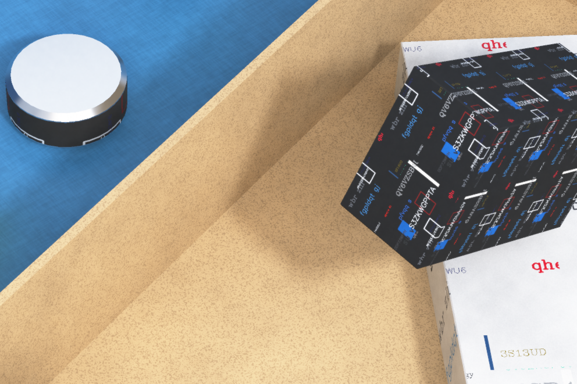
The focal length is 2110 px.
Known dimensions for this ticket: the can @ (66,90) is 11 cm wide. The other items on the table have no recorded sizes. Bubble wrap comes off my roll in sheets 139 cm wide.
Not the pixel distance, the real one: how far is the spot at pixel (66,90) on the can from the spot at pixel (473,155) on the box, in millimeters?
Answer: 479 millimeters
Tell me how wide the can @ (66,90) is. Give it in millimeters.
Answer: 110 millimeters
